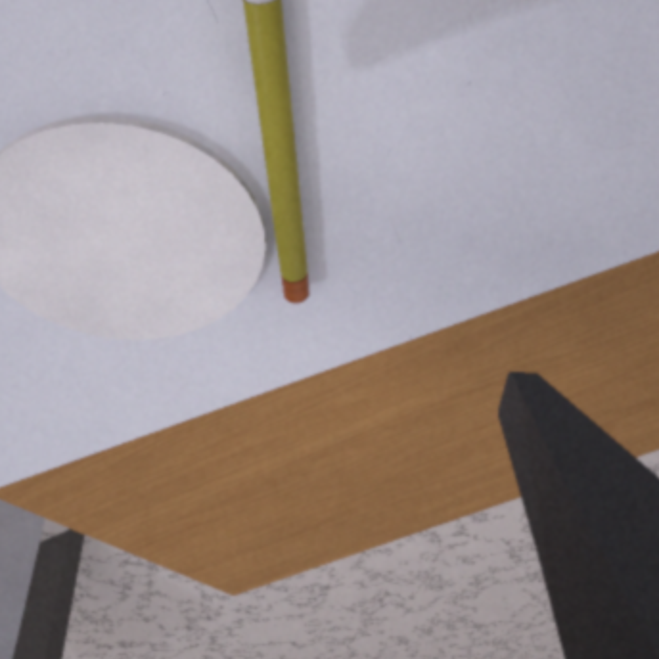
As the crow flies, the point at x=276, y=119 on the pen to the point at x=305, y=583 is 2562 millimeters.
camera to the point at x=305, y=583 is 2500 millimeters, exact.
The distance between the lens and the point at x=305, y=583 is 2500 millimeters.
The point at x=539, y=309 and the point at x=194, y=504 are 220 millimeters apart.
